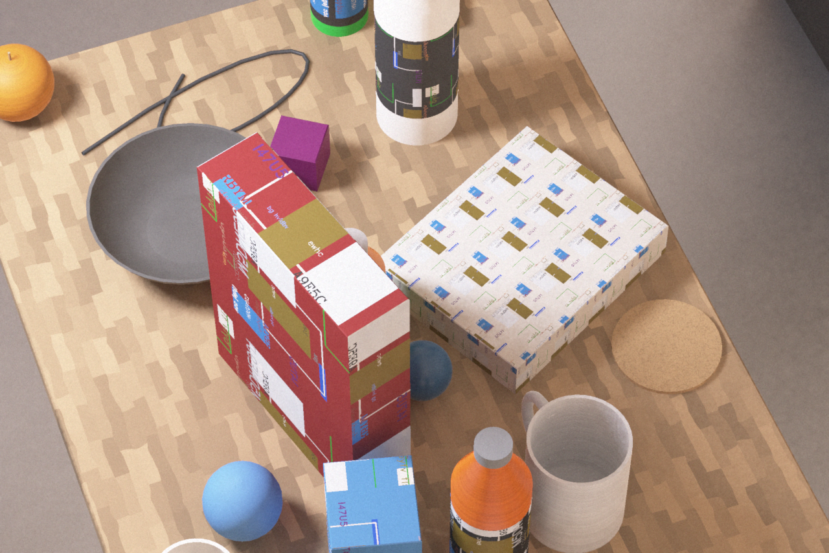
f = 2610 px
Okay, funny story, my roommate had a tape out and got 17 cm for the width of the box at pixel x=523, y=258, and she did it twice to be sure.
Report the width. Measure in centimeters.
17 cm
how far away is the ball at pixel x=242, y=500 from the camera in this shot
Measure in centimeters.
172 cm
